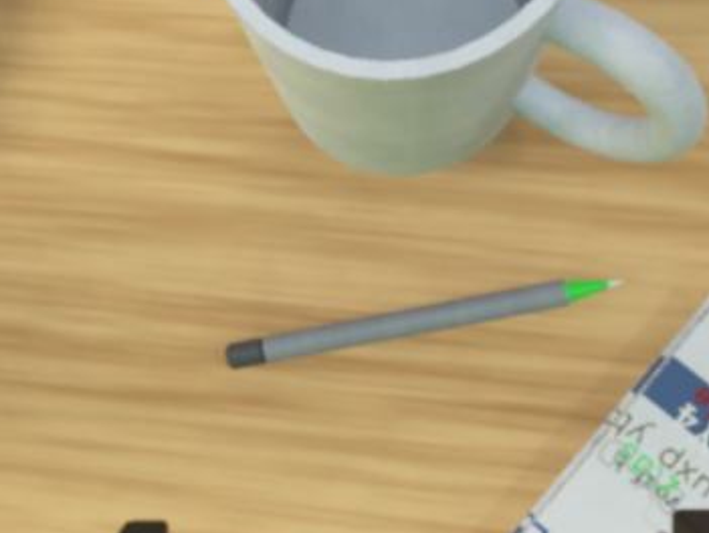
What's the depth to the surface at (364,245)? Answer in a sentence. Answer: The camera is separated from the surface at (364,245) by 23 centimetres.
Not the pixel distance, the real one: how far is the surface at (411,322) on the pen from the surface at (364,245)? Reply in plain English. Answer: Straight-line distance, the surface at (411,322) on the pen to the surface at (364,245): 2.5 centimetres.
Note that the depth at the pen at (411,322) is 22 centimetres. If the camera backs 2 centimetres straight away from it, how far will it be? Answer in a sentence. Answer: That comes to 24 centimetres.
